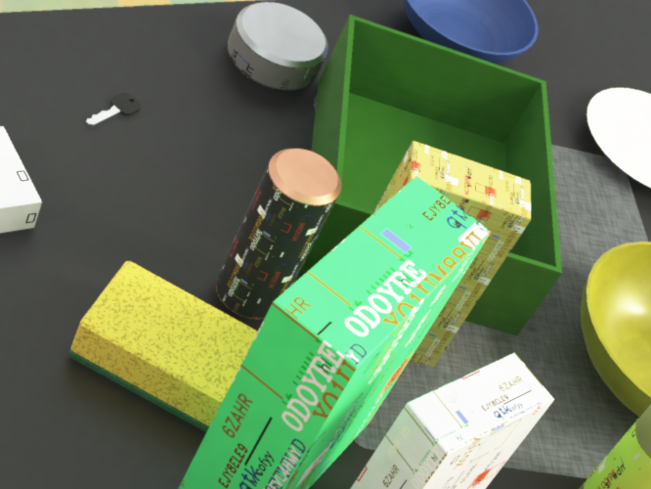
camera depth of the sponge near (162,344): 945 mm
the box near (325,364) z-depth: 767 mm
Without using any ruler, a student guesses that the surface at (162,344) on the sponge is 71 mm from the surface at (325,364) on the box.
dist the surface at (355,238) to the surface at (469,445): 137 mm
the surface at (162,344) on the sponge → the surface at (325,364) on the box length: 210 mm
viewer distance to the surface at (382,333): 778 mm
